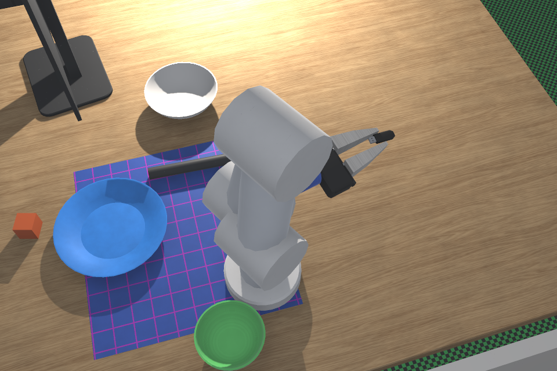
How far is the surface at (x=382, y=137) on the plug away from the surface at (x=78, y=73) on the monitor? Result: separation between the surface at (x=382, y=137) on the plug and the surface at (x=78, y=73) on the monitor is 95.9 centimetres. I get 95.9 centimetres.
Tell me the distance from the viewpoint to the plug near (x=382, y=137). The depth is 144.6 centimetres.
